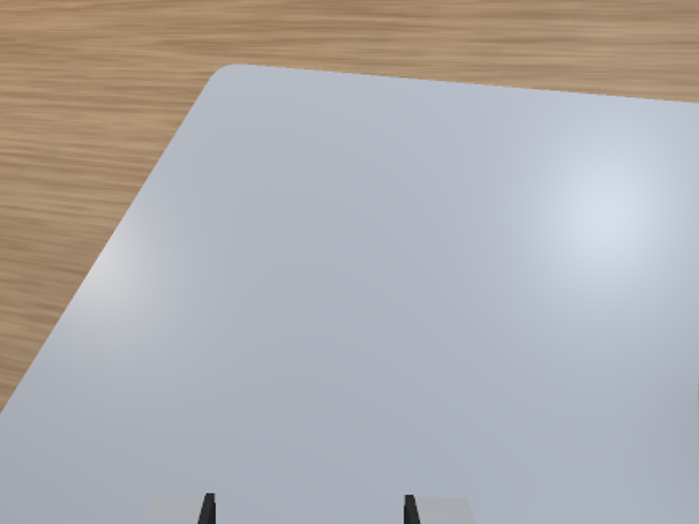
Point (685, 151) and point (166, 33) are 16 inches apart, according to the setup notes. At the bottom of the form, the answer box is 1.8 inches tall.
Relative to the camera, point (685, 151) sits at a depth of 17.2 inches.
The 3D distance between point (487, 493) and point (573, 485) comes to 1.5 inches.
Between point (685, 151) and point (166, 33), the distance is 16 inches.
